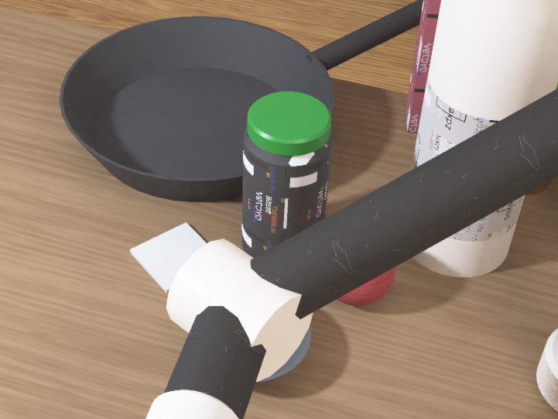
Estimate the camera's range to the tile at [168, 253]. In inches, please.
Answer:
29.7 inches
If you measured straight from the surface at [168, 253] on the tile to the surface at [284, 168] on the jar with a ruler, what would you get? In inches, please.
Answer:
5.5 inches
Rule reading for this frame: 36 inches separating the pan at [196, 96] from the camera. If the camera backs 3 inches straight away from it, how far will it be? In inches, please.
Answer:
39 inches
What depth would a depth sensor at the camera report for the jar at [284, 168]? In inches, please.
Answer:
26.7 inches
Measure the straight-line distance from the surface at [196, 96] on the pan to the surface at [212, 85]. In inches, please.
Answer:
0.9 inches
